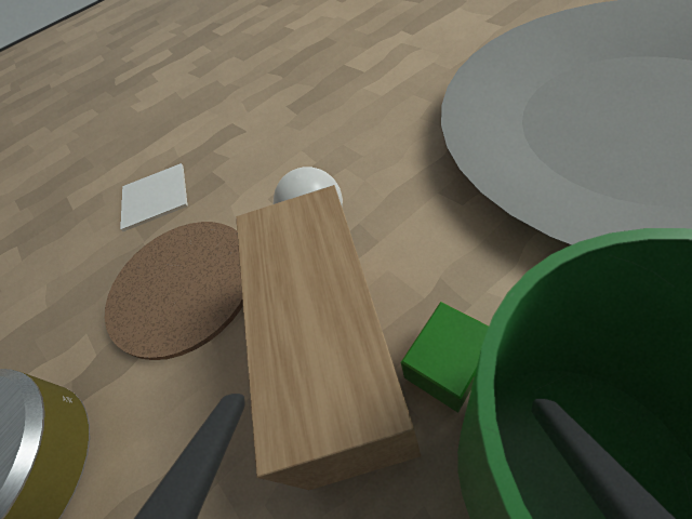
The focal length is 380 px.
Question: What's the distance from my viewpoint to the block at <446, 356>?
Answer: 149 mm

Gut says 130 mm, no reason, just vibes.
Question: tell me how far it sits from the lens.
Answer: 149 mm

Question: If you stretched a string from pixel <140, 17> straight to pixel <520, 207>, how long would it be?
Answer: 576 mm

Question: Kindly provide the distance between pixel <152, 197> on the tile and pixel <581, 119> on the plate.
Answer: 294 mm

